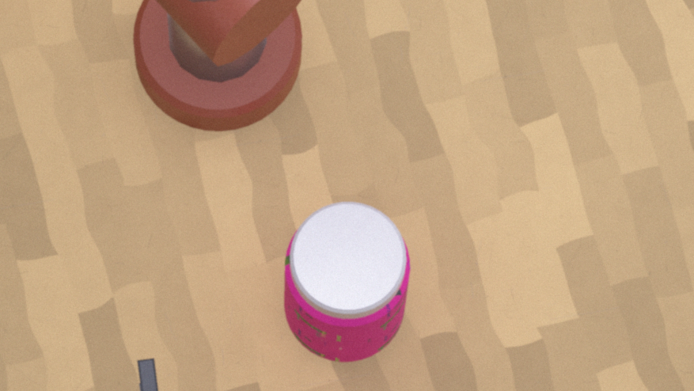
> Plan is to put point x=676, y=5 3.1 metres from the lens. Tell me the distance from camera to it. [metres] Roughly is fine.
2.4 metres
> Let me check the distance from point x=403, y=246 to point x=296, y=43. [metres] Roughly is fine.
0.2 metres
